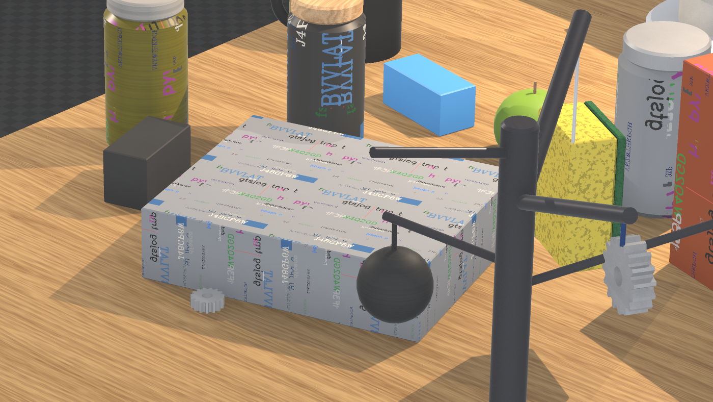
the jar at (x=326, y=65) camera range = 235cm
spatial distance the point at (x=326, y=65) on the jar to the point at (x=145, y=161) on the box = 17cm
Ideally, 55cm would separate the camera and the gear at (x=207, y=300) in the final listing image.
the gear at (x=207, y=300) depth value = 216cm
